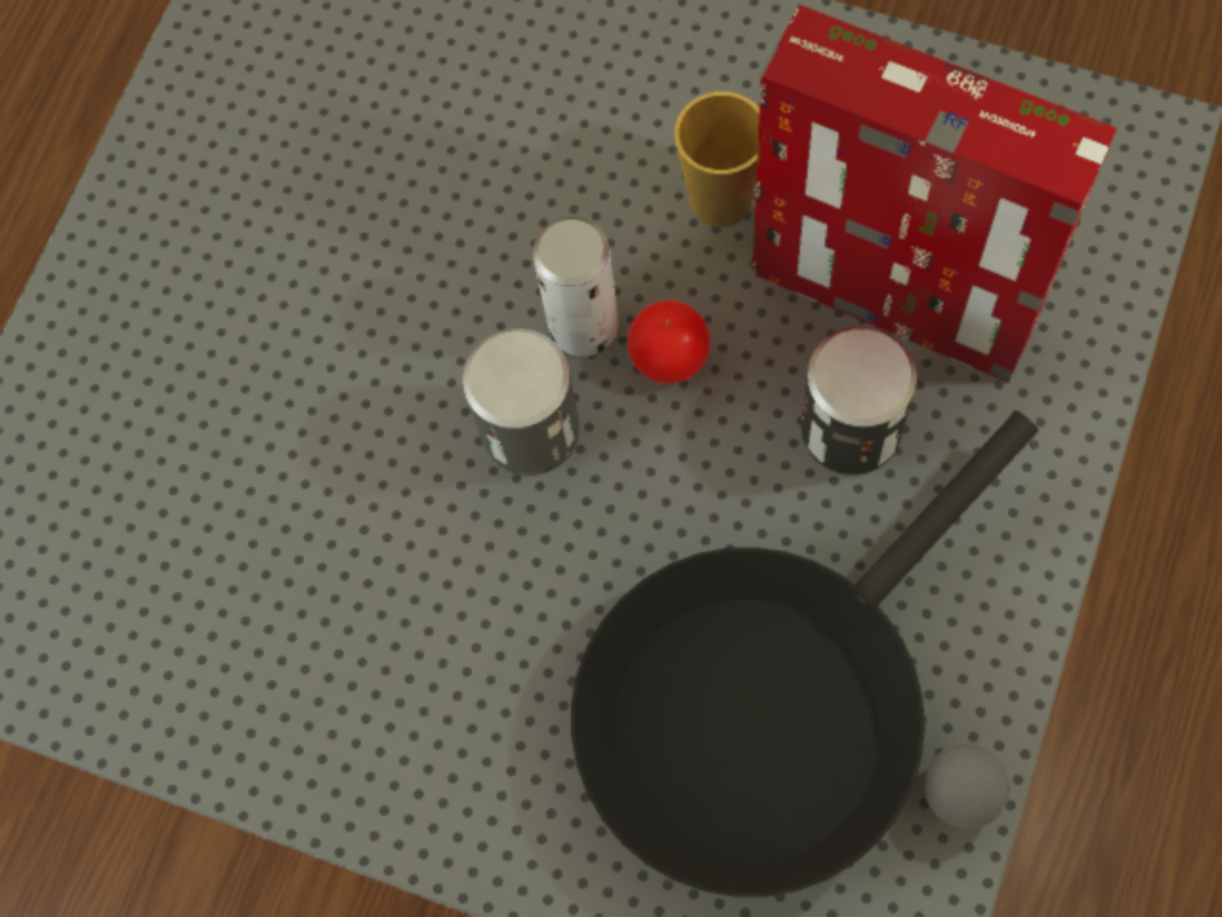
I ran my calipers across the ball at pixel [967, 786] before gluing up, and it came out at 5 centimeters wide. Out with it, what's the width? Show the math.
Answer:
True size = 5.0 cm, as given
Answer: 5.0 cm
